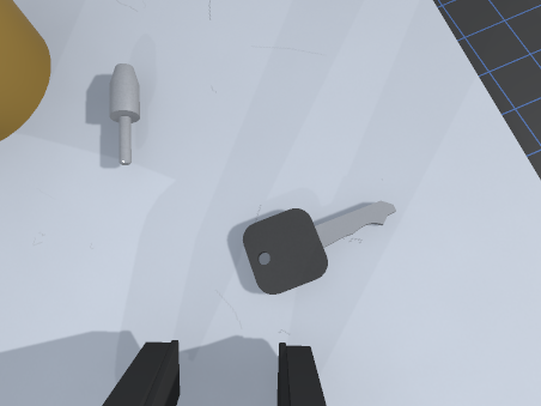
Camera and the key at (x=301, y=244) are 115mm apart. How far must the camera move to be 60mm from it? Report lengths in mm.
55
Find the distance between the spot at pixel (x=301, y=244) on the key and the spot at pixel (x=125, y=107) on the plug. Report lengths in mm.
77
